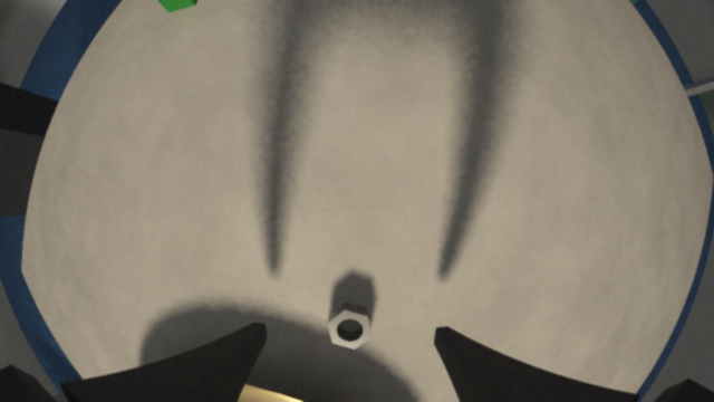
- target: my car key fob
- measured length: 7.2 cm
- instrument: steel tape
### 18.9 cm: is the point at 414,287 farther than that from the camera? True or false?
false

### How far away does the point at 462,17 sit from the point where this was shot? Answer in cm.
12 cm

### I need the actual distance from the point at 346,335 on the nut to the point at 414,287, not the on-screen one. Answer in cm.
4.1 cm

